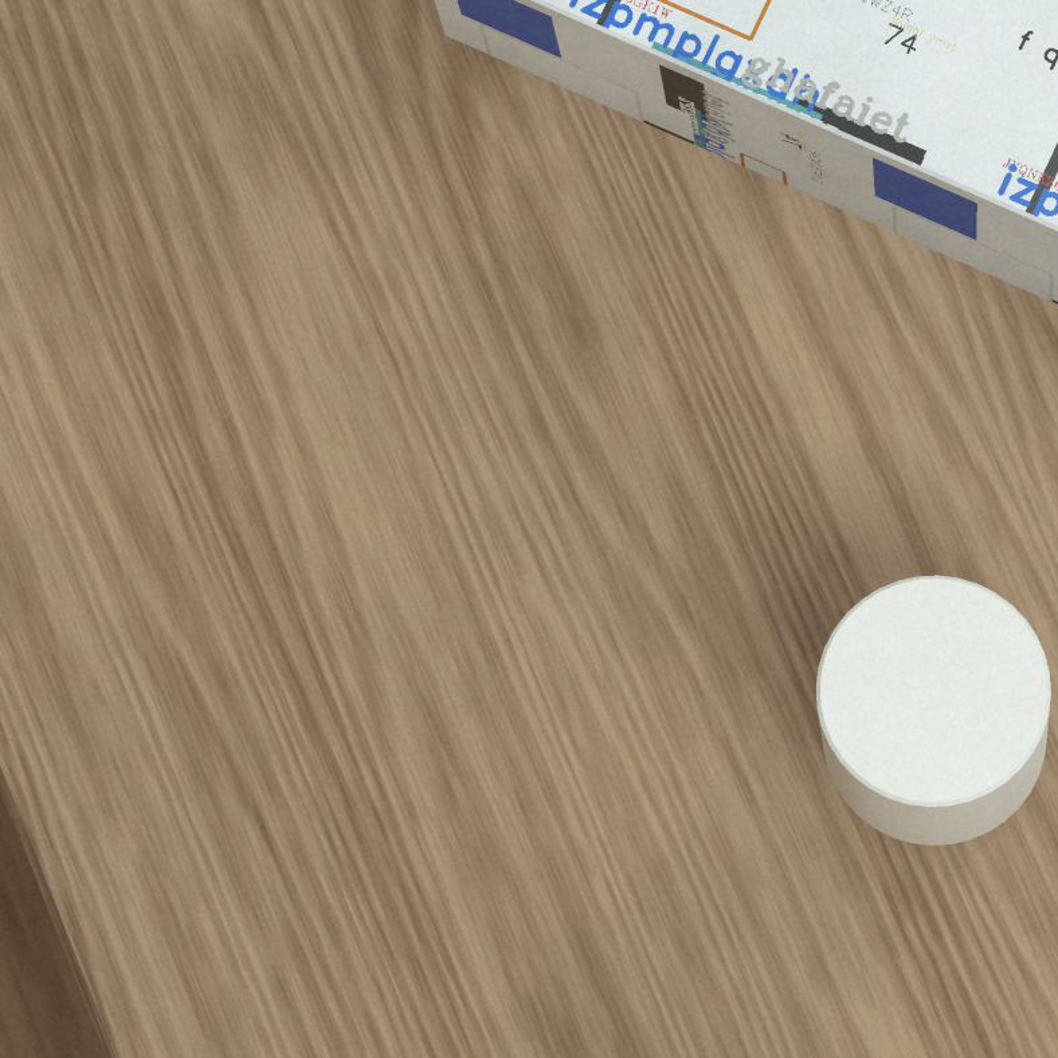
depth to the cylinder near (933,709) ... 101.4 cm
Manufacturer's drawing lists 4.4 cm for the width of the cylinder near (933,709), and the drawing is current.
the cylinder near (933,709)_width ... 4.4 cm
